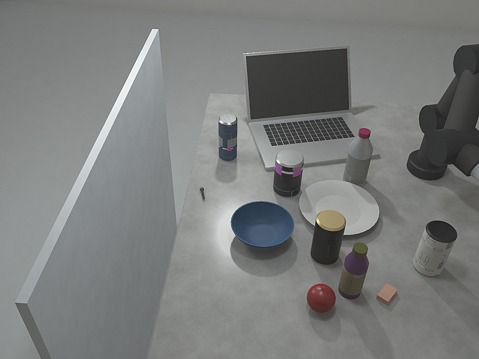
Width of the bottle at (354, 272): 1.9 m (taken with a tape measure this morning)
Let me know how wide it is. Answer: 1.9 m can't be right. It looks like about 1.9 in.
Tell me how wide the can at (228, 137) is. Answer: 2 in
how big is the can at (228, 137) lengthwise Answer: 5.5 in
